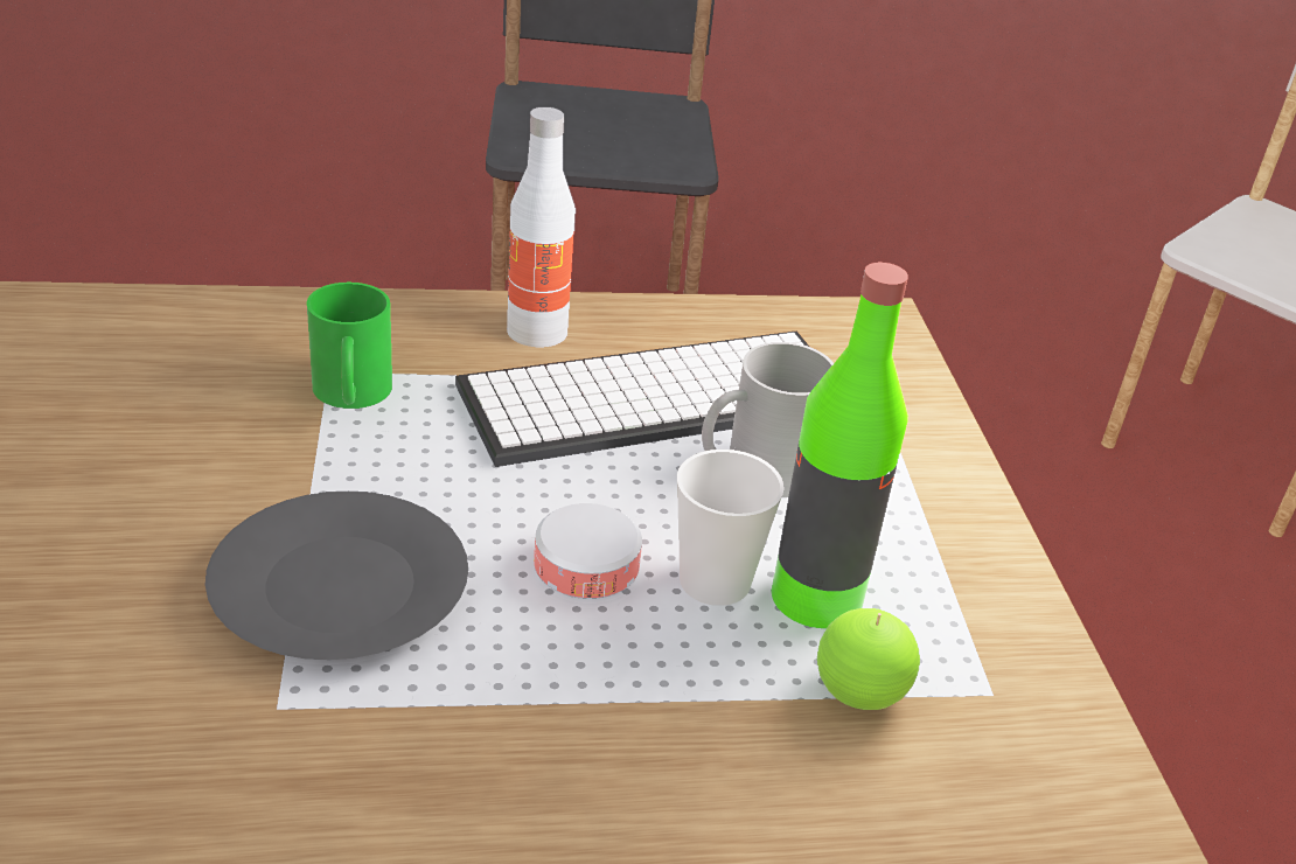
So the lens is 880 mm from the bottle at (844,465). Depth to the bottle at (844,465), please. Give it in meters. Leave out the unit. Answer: 0.88
